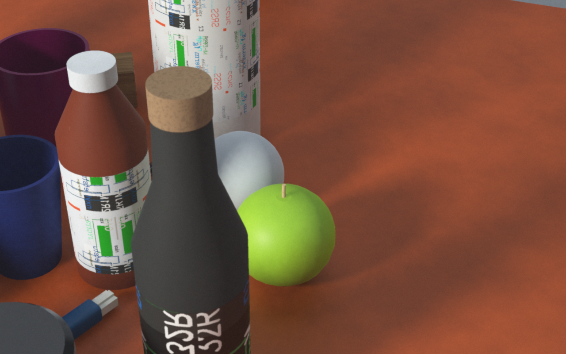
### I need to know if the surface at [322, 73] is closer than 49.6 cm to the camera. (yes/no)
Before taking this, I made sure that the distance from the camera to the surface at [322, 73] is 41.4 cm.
yes

